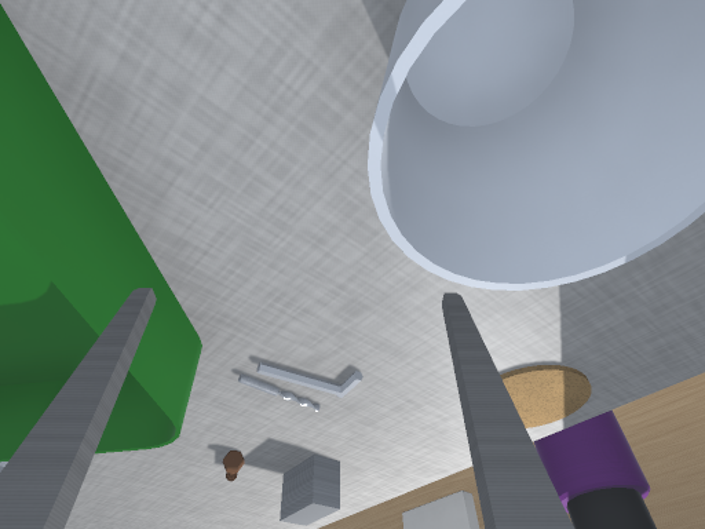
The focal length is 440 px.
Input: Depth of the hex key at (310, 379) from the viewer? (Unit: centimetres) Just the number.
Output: 29.5
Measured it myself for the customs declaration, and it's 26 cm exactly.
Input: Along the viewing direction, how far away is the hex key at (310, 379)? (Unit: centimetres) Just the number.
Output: 26
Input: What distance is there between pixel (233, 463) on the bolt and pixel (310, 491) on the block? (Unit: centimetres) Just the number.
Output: 6
